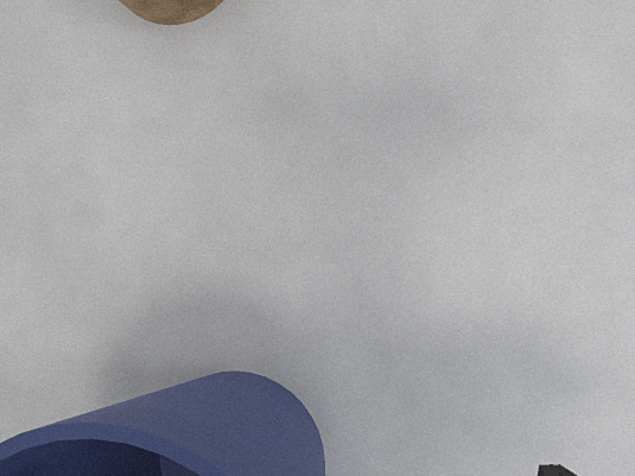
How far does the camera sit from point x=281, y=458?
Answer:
12.2 centimeters.
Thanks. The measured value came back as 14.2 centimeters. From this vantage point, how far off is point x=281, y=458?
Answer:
14.2 centimeters.
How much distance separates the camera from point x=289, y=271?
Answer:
21.3 centimeters.
